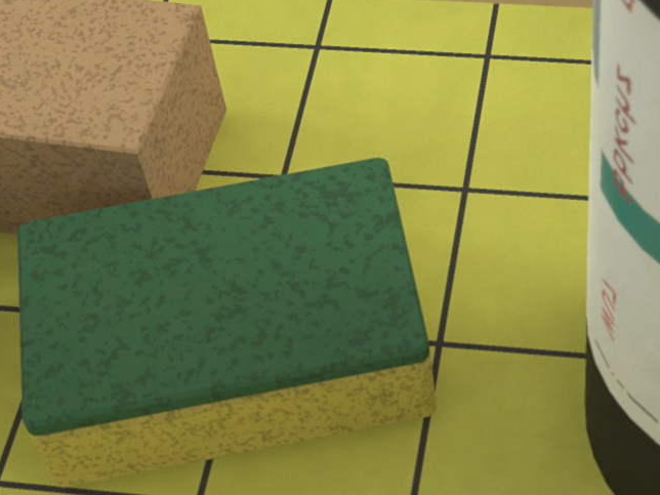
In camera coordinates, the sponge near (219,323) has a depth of 35.9cm.
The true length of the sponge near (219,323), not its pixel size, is 9.3cm.
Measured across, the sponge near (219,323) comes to 6.6cm.
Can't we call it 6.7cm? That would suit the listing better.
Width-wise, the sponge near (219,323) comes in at 6.6cm.
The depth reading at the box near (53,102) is 39cm.
